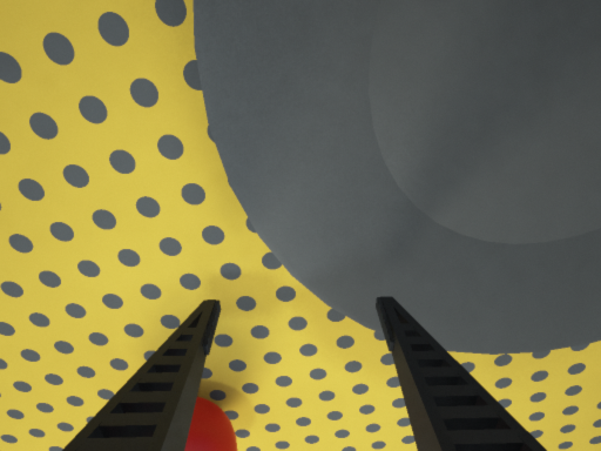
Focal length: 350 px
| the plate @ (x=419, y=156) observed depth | 5in |
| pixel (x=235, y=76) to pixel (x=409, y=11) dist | 2in |
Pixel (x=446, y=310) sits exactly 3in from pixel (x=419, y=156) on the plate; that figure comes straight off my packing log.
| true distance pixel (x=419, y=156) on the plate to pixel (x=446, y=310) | 3in |
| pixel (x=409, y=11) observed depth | 5in |
